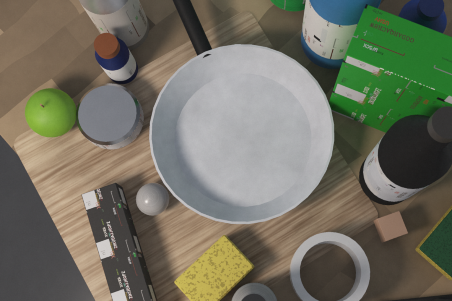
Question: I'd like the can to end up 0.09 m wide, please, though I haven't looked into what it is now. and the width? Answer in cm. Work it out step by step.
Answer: Distance ≈ 86.0 cm
Opposite edges: (86, 92), (133, 140)
Size in the image = √((133 - 86)² + (140 - 92)²) = 67 px
Focal length ≈ 650 px
True size = distance × size in the image / focal length = 86.0 × 67 / 650 = 8.9 cm
